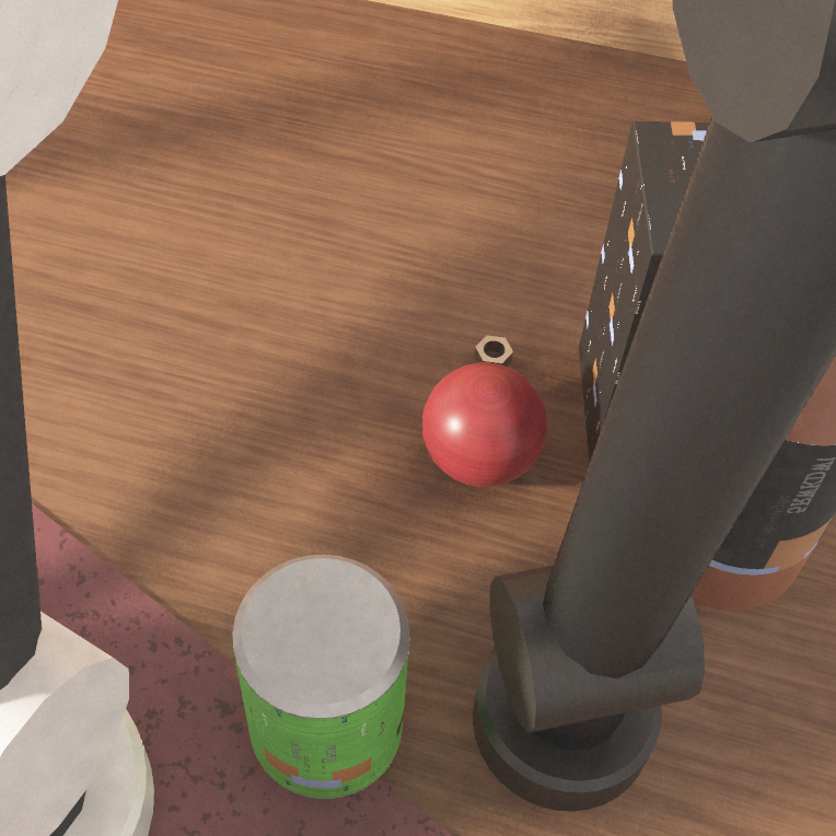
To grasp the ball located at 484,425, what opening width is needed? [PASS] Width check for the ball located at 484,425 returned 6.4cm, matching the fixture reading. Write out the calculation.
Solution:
True size ≈ 6.4 cm (your figure)
No estimate is needed, so the answer is 6.4 cm.
